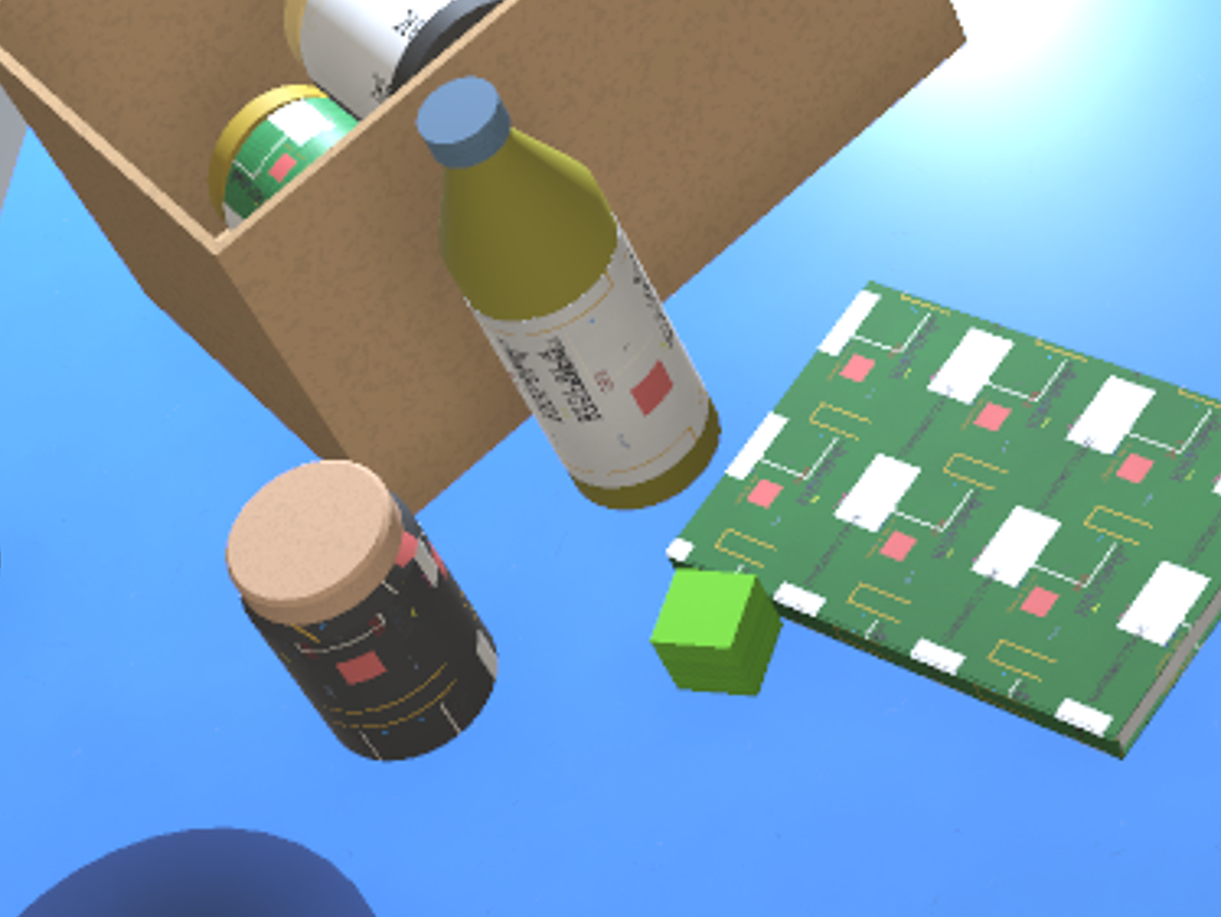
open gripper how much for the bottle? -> 0.2 ft
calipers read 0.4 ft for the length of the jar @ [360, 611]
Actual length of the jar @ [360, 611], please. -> 0.4 ft
